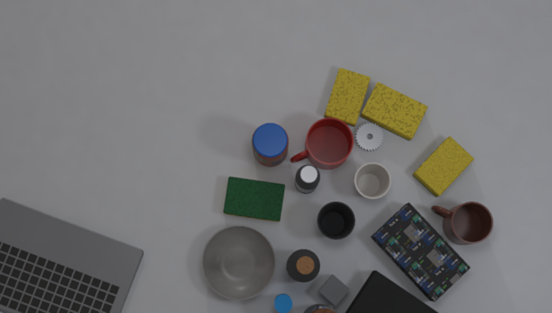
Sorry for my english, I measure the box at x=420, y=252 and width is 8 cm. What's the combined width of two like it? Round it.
That would be 16 cm.
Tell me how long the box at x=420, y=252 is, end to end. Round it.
It's 14 cm long.
